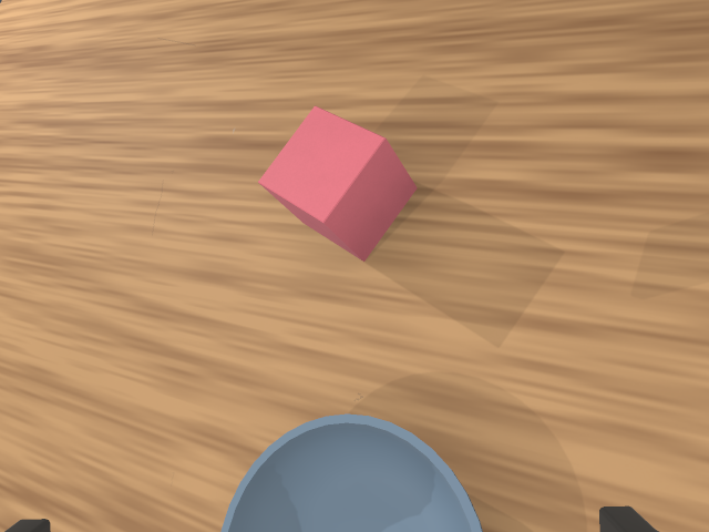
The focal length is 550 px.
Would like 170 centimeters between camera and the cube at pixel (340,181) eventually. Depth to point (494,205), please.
I'd say 22.8 centimeters.
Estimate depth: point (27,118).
Point (27,118) sits about 40.6 centimeters away.
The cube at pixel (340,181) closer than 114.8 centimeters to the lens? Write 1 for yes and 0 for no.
1
